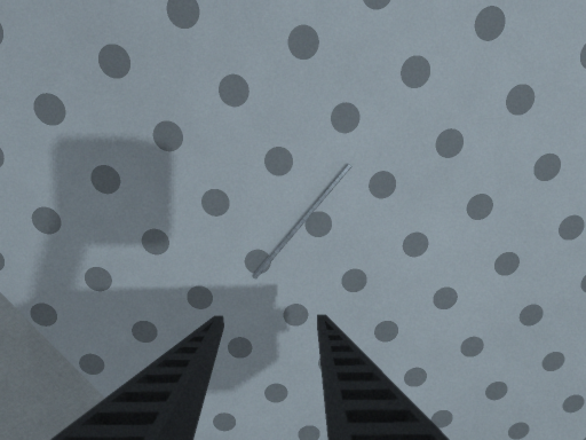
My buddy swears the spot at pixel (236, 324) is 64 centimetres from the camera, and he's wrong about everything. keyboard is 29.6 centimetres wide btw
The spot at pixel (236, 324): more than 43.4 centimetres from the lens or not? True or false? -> False
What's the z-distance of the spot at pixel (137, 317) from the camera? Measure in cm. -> Roughly 16.1 centimetres
